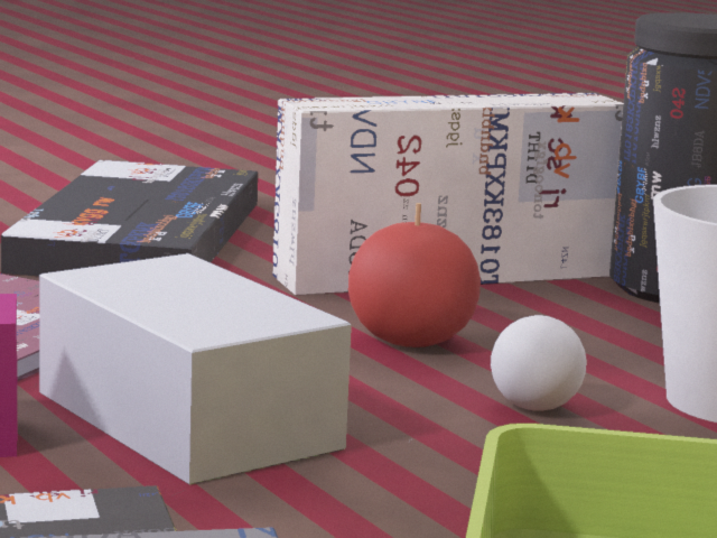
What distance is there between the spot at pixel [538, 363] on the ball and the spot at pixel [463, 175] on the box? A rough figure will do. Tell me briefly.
approx 8 inches
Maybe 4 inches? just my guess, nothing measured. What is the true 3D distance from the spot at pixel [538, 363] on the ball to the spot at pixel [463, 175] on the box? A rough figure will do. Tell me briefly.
Approximately 8 inches.
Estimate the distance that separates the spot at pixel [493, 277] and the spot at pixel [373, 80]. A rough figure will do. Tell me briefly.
approx 26 inches
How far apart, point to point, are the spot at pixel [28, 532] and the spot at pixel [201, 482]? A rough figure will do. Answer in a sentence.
They're about 5 inches apart.
